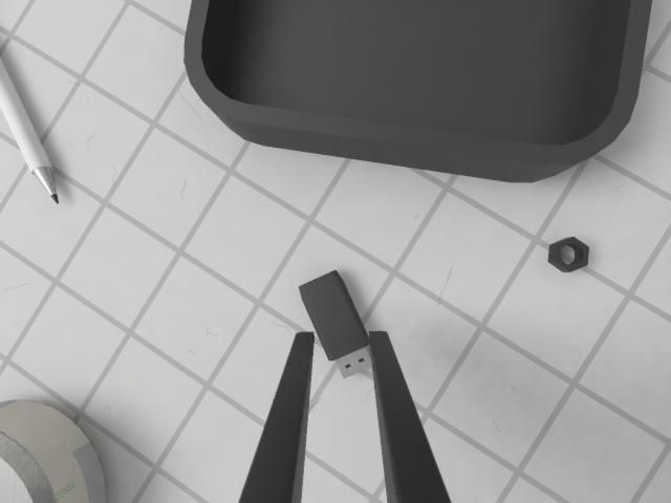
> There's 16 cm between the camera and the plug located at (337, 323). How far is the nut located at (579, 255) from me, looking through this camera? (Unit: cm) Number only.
15.8
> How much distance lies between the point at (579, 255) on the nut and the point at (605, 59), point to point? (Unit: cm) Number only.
7.5
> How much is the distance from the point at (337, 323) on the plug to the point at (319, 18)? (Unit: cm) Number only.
13.3
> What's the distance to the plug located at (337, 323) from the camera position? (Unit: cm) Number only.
16
